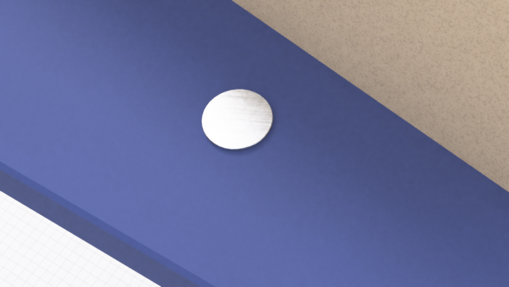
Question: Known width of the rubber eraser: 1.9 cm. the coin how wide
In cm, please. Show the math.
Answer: Distance ≈ 36.1 cm
Edge pixels: (201, 120), (272, 120)
Span in pixels = 272 - 201 = 71 px
Focal length ≈ 1000 px
Real span = distance · span in pixels / focal length = 36.1 · 71 / 1000 = 2.6 cm
